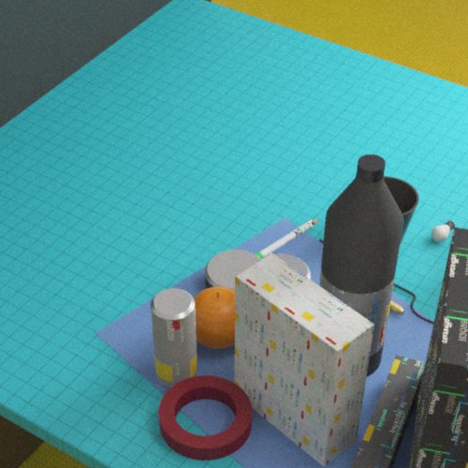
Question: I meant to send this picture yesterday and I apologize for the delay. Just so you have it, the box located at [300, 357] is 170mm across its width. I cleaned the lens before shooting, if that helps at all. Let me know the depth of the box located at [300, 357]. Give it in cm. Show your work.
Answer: Actual span = 17.0 cm (as stated)
Endpoints: (235, 302), (361, 405)
Apparent span = √((361 − 235)² + (405 − 302)²) = 163 px
Focal length ≈ 1030 px
Distance from the camera = focal length × actual span ÷ apparent span = 1030 × 17.0 ÷ 163 = 107.4 cm
